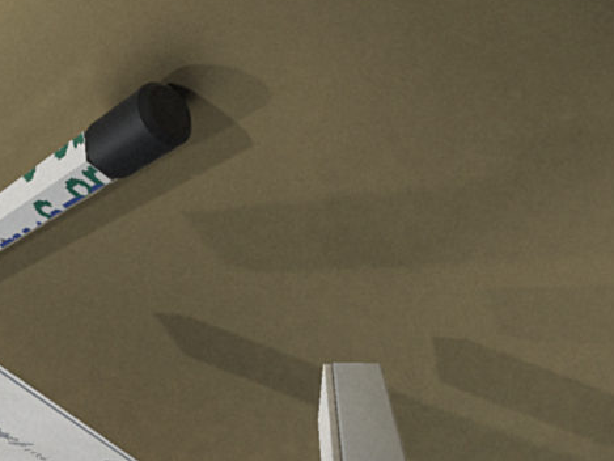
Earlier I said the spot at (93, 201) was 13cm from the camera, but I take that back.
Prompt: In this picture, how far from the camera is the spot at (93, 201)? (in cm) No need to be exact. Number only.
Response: 11

